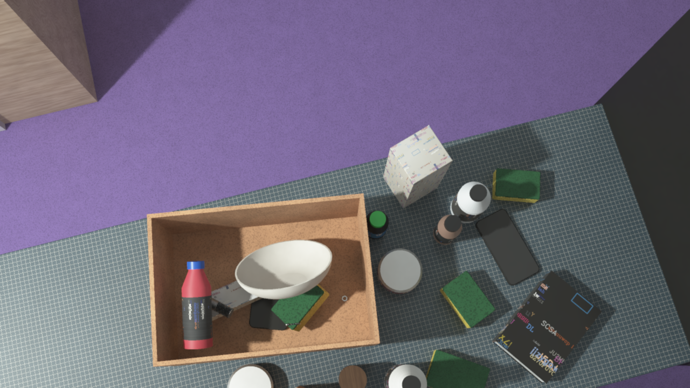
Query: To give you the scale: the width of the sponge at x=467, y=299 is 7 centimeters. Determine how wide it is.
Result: 7 centimeters
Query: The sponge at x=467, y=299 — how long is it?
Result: 10 centimeters
